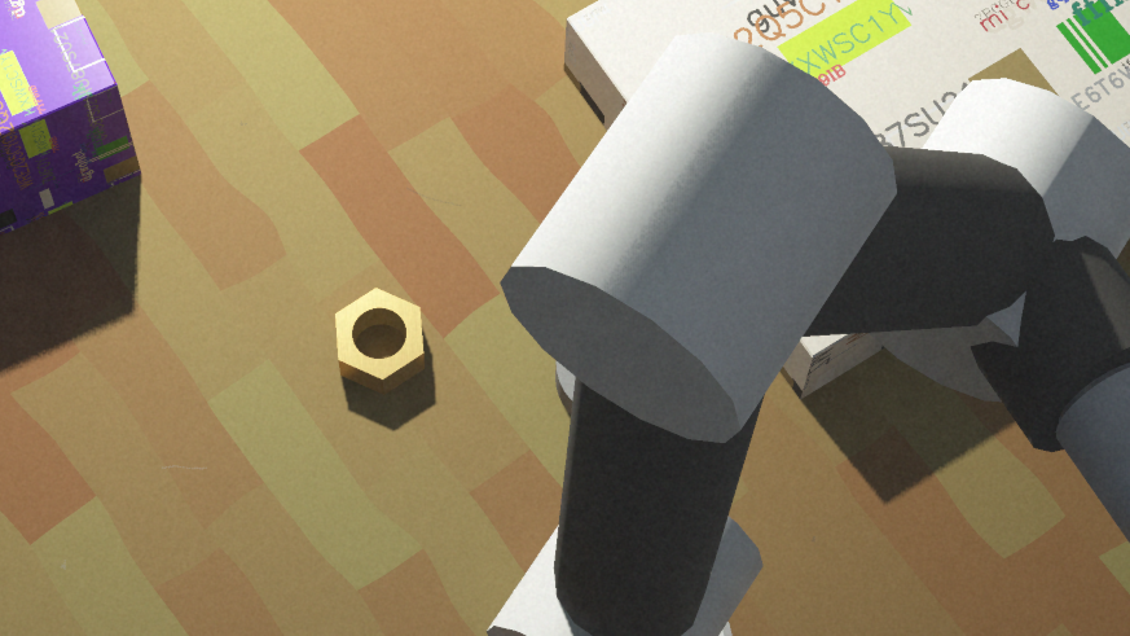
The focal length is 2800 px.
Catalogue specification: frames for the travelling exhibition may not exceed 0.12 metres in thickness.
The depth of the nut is 1.27 metres.
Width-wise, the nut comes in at 0.04 metres.
